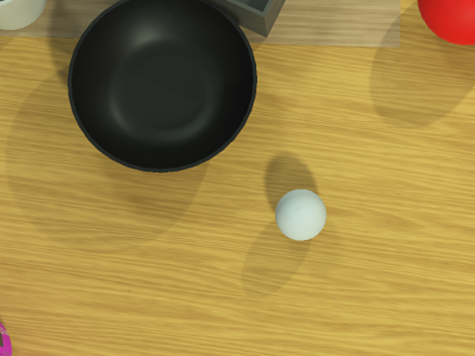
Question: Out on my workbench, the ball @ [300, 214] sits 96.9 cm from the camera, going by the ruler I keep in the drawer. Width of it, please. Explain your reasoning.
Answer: Depth ≈ 96.9 cm (as stated)
Edges: (282, 232), (318, 196)
Size in pixels = √((318 − 282)² + (232 − 196)²) = 51 px
Focal length ≈ 1550 px
Actual size = depth × size in pixels ÷ focal length = 96.9 × 51 ÷ 1550 = 3.2 cm
